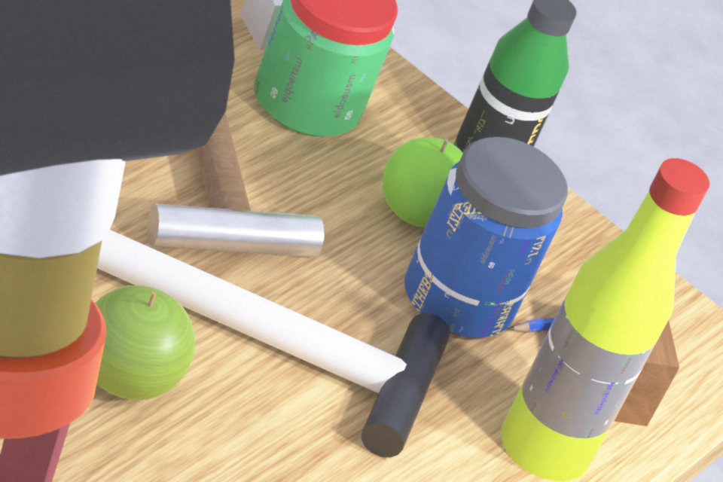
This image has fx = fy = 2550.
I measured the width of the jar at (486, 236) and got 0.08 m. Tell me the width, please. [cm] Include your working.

Actual size ≈ 8.0 cm, as given
No estimate is needed, so the answer is 8.0 cm.
